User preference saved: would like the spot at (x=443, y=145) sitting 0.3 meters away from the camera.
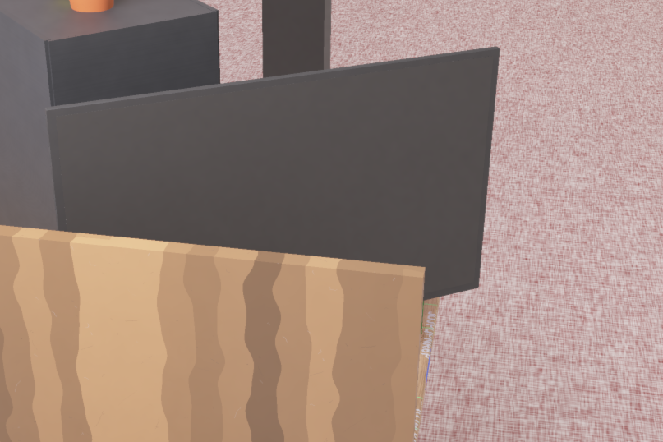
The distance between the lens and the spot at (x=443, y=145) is 1.4 meters.
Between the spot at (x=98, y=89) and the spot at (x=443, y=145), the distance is 0.4 meters.
